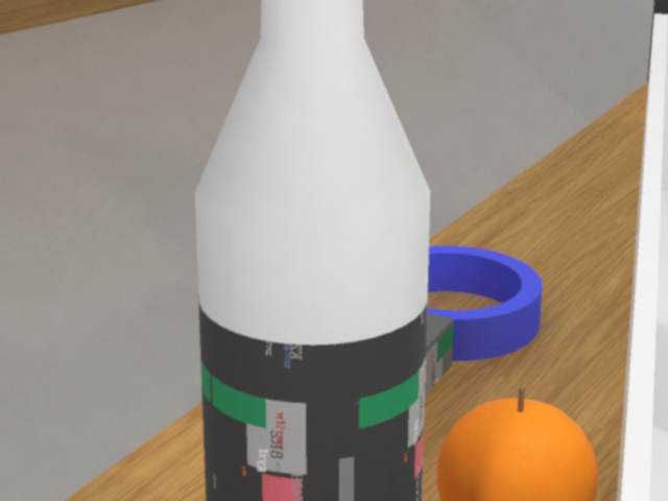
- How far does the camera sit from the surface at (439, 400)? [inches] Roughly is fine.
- about 29 in
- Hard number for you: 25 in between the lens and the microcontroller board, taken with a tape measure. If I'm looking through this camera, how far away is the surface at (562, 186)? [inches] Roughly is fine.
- about 40 in
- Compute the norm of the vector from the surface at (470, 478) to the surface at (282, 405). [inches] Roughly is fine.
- about 6 in
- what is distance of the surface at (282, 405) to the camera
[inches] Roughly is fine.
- about 19 in
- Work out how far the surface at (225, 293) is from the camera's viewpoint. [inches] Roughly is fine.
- about 19 in
